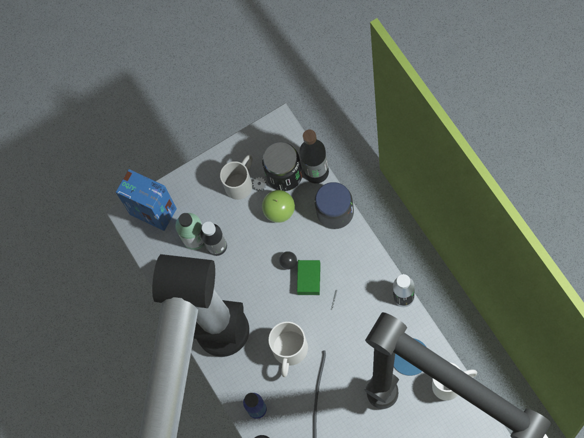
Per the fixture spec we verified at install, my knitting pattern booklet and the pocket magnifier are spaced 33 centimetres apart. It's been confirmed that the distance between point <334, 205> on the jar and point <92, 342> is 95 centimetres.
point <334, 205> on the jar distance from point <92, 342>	95 centimetres
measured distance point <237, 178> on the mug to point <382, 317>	68 centimetres
